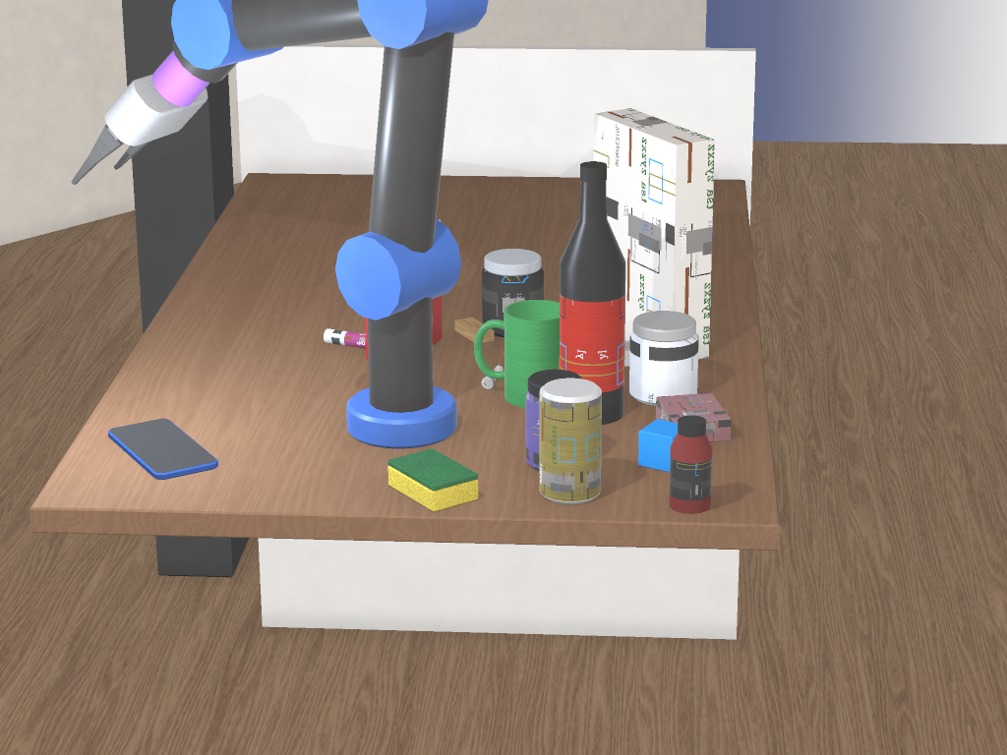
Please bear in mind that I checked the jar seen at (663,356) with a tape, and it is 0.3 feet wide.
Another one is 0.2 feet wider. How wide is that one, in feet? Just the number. 0.5
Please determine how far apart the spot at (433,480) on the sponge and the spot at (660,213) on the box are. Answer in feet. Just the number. 2.1
